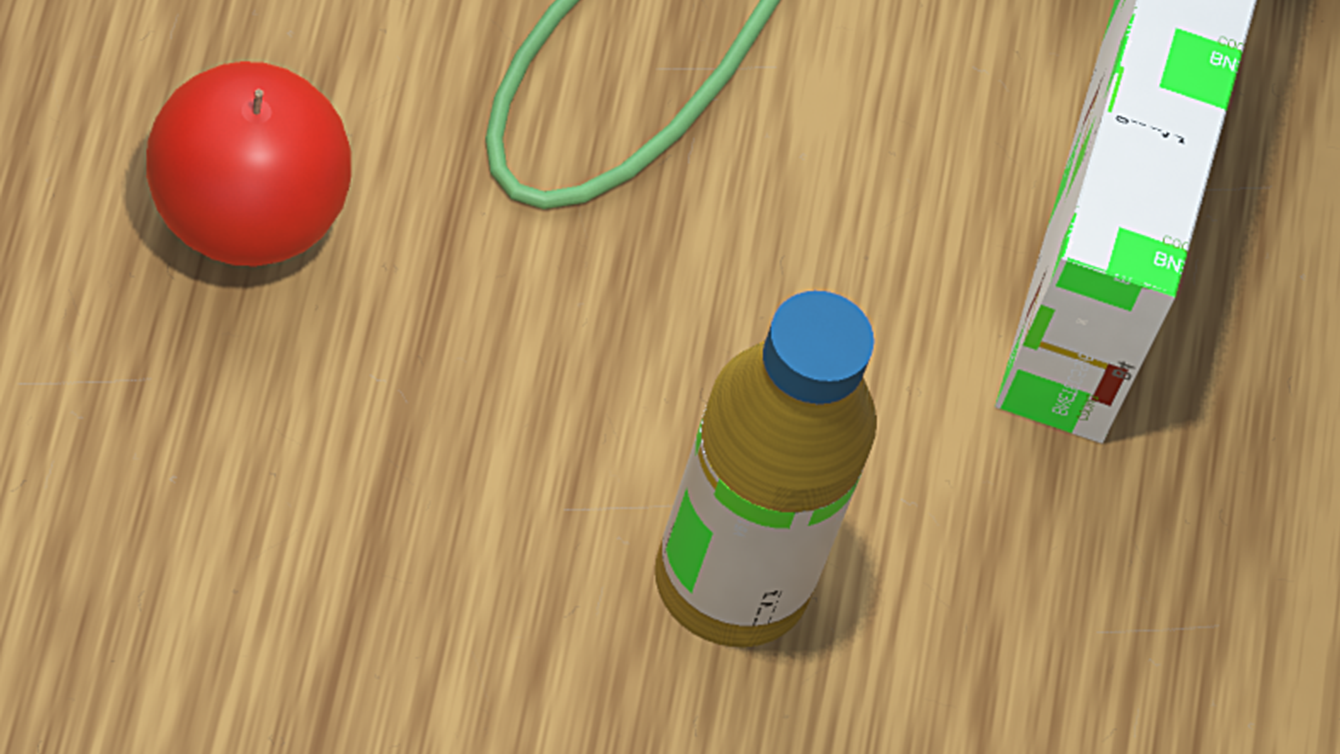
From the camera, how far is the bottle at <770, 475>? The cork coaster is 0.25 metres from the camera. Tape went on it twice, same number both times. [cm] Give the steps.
Real size ≈ 4.9 cm
Opposite edges: (695, 440), (852, 496)
Apparent size = √((852 - 695)² + (496 - 440)²) = 167 px
Focal length ≈ 4340 px
Distance from the camera = focal length · real size / apparent size = 4340 · 4.9 / 167 = 127.3 cm
